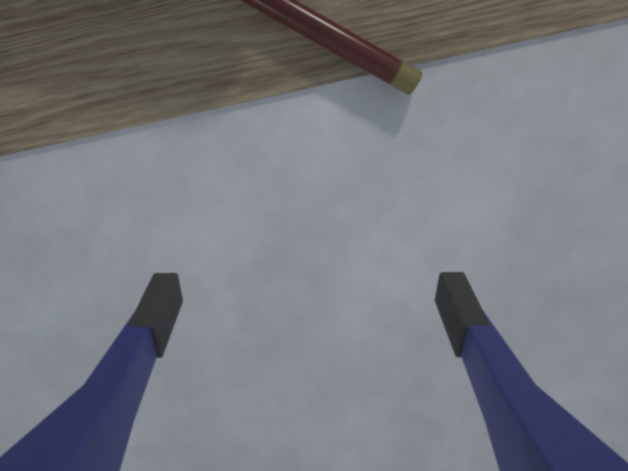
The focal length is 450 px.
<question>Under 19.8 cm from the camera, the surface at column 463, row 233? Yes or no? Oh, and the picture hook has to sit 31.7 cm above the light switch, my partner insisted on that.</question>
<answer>no</answer>
